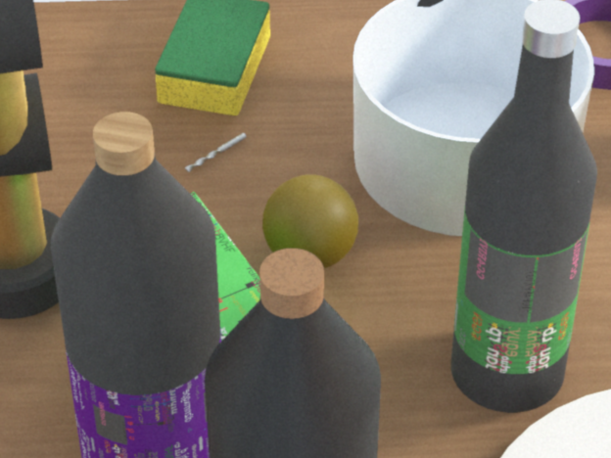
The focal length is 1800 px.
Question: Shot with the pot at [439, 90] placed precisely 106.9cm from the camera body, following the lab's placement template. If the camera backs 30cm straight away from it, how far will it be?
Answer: 136.9cm

